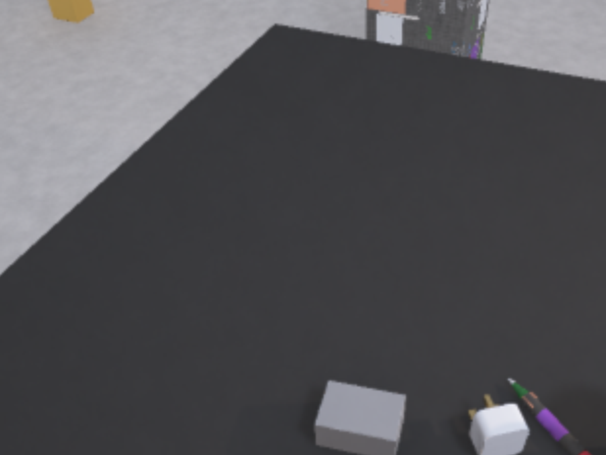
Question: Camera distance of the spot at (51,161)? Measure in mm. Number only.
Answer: 2292

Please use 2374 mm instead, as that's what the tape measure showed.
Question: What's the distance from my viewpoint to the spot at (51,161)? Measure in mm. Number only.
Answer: 2374

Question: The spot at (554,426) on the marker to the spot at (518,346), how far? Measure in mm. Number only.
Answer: 104

